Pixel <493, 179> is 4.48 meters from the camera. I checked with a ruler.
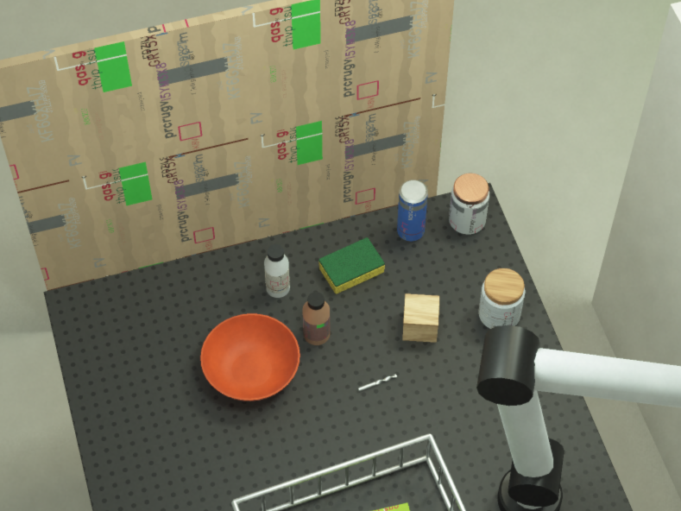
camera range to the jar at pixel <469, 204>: 3.38 meters
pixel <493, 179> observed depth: 4.48 meters
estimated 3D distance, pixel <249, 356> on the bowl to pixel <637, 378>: 0.93 meters
